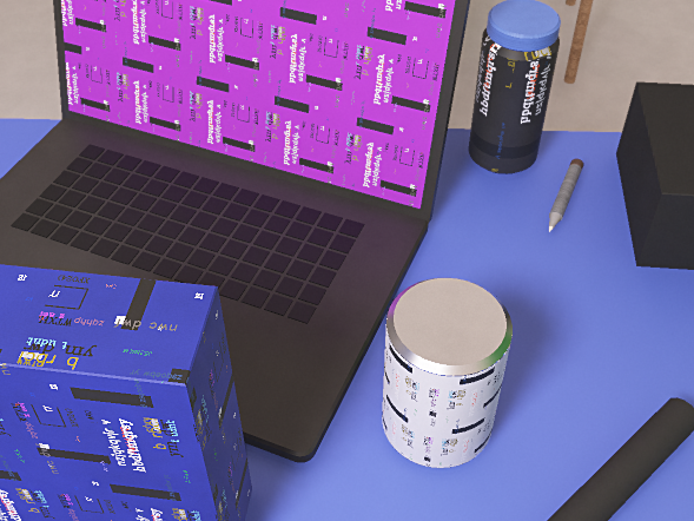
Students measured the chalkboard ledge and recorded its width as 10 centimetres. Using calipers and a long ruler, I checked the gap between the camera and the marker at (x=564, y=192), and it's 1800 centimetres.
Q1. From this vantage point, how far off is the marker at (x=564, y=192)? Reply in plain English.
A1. I think there's been a mix-up: it looks like 73 centimetres, not 1800 centimetres.

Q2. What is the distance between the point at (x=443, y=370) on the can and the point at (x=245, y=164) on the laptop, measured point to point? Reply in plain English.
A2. Estimated: 33 centimetres.

